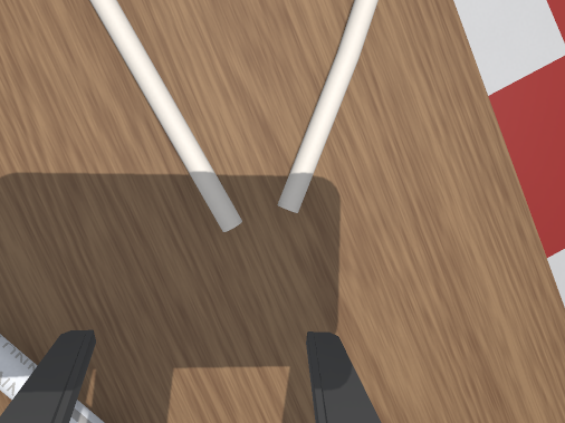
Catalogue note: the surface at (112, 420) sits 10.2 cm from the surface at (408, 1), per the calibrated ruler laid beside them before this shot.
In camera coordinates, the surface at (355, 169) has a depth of 9.9 cm.
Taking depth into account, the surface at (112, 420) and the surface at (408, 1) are 10.2 cm apart.
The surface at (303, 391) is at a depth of 10.2 cm.
